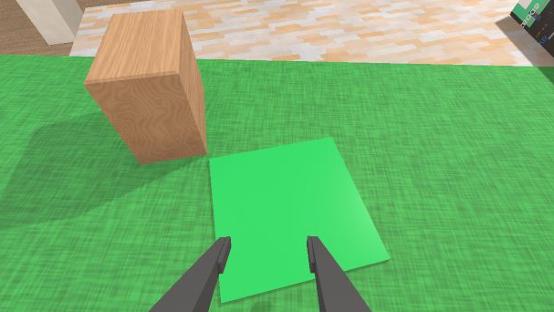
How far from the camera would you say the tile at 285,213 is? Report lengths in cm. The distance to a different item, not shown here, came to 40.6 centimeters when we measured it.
roughly 18.2 centimeters

